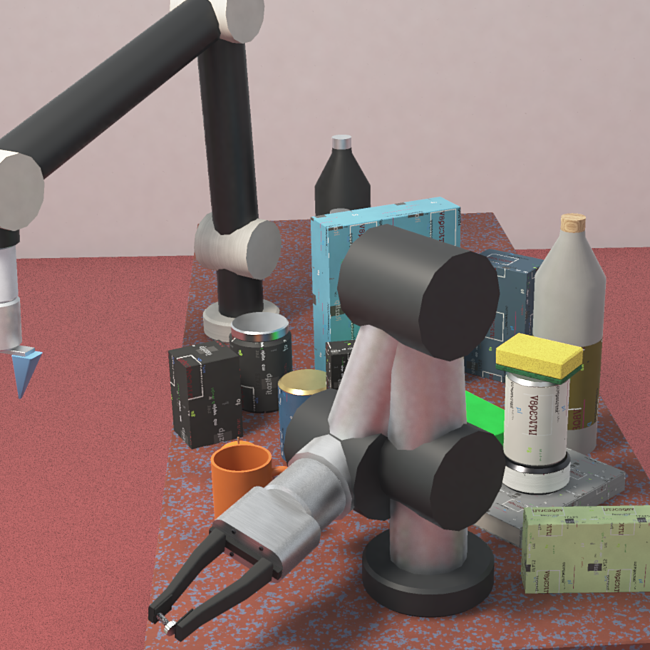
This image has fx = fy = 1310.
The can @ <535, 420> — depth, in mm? 1511
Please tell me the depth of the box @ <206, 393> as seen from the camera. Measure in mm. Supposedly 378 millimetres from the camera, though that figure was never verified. 1713
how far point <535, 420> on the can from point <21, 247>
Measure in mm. 3332
